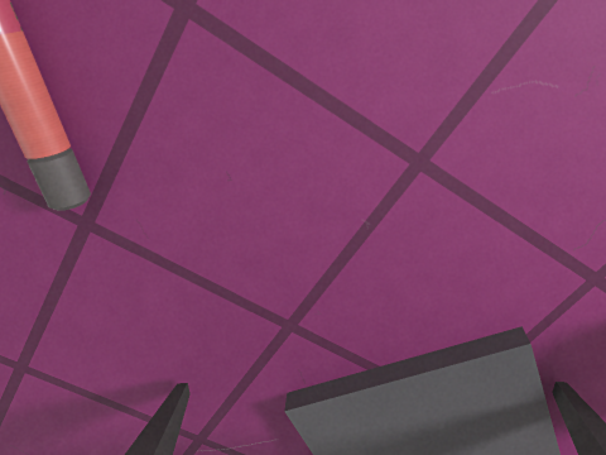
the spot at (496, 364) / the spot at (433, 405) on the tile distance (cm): 2.1
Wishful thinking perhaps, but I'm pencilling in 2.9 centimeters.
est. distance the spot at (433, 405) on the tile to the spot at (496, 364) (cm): 2.1
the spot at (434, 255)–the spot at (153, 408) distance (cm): 9.6
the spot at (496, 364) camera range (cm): 11.8
